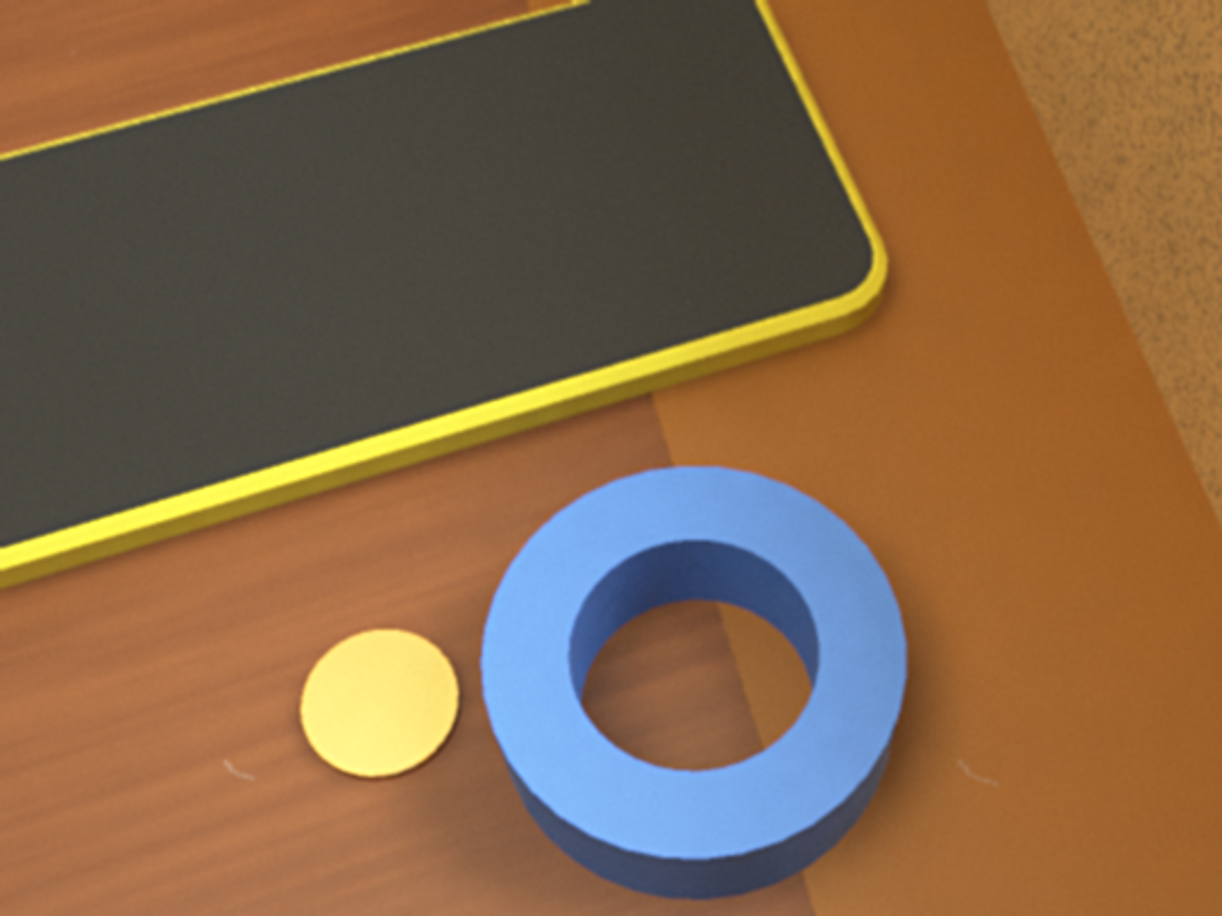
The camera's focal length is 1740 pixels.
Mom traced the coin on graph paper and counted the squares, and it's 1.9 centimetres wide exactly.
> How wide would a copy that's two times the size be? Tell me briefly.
Going by the figure you gave, it's 3.8 centimetres.
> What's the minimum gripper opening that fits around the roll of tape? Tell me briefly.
4.7 centimetres
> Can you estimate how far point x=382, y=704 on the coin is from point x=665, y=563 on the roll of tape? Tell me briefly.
I get 3.9 centimetres.
